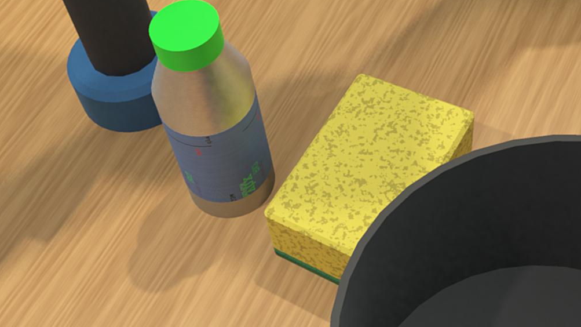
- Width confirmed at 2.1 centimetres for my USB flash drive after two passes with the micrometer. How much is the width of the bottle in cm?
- I'd estimate 4.4 centimetres.
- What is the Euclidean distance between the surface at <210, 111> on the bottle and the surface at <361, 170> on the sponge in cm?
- Looks like 7.7 centimetres.
